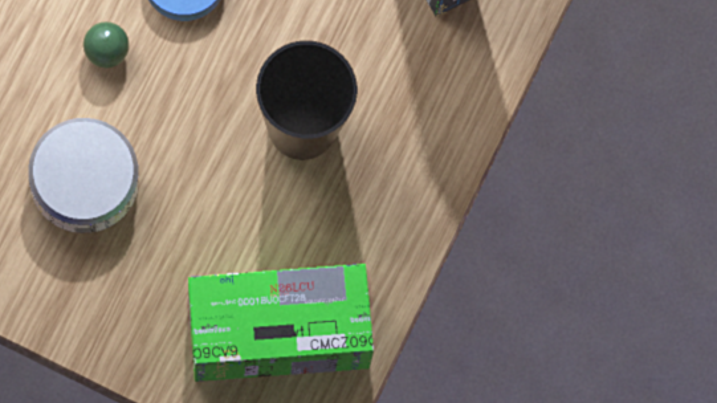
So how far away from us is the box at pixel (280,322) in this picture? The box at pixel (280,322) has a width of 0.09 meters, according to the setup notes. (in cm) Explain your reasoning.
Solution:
Real size ≈ 9.0 cm (given)
Opposite edges: (277, 271), (284, 374)
Apparent size = sqrt((284 - 277)^2 + (374 - 271)^2) = 103 px
Focal length ≈ 3780 px
Distance = focal length * real size / apparent size = 3780 * 9.0 / 103 = 330.3 cm
